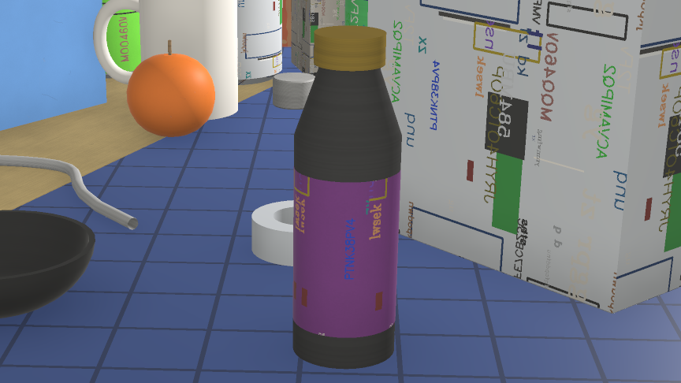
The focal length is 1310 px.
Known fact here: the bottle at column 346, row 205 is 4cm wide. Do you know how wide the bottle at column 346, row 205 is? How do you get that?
True size = 4.0 cm (from the question)
There's nothing to calculate: the width is 4.0 cm.
